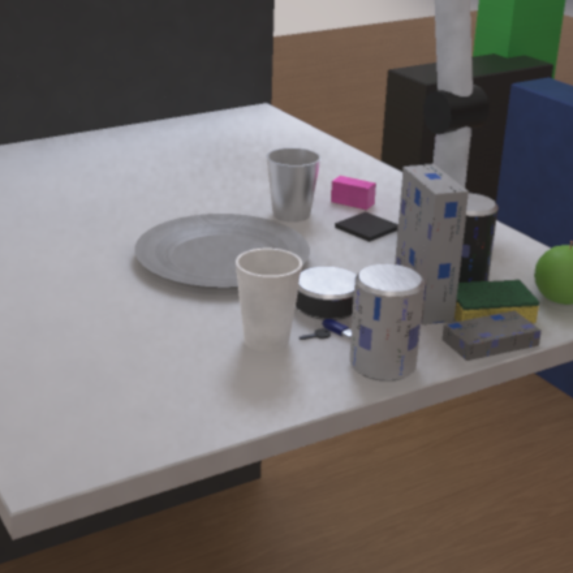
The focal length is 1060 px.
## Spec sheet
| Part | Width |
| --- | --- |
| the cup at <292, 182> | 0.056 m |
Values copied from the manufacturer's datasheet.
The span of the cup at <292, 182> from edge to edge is 0.056 m.
